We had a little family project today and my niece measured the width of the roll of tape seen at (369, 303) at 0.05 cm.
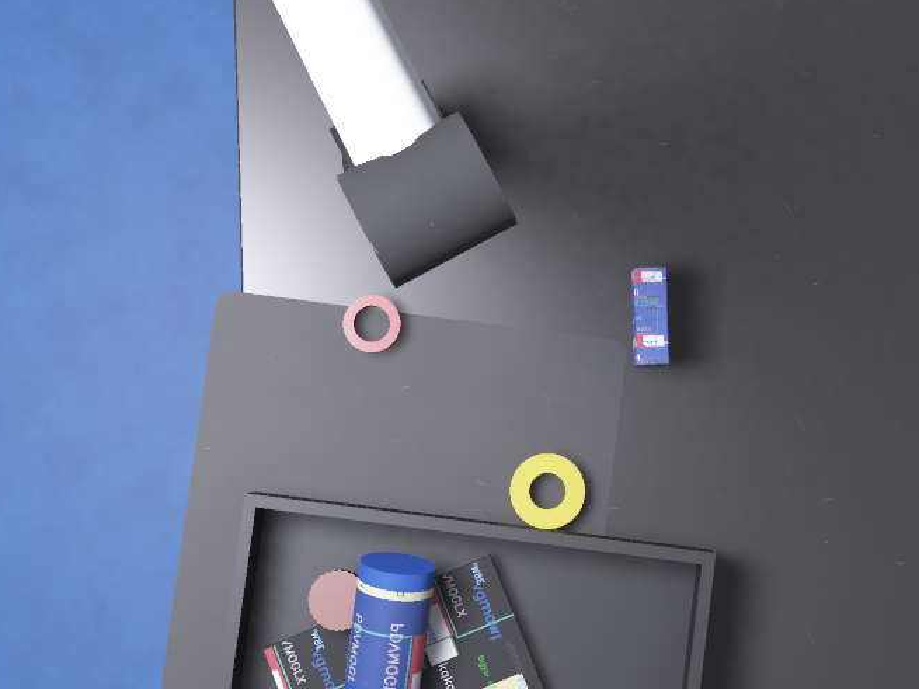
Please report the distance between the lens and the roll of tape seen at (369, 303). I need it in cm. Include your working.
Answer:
0.05 cm can't be right, so I'll go by the picture.
Actual size ≈ 4.9 cm
Edge pixels: (344, 324), (400, 324)
Apparent size = 400 − 344 = 56 px
Focal length ≈ 2490 px
Distance = focal length × actual size ÷ apparent size = 2490 × 4.9 ÷ 56 = 217.9 cm
